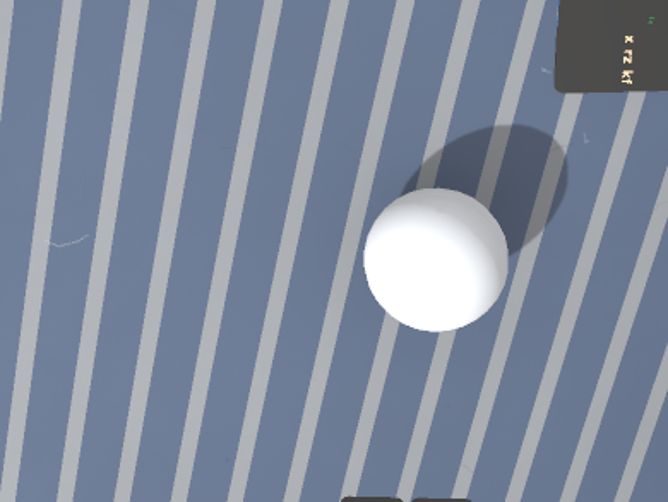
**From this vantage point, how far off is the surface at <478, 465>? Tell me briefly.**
Approximately 31.5 cm.

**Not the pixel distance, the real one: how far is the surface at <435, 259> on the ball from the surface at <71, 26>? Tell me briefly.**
12.7 cm or so.

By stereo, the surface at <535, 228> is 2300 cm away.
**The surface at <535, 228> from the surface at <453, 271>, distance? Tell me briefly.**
Looks like 5.5 cm.

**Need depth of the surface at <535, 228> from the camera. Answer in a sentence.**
Roughly 28.6 cm. The 2300 cm figure must have the wrong number or unit.

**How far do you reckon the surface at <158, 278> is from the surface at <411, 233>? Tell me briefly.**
Roughly 8.8 cm.

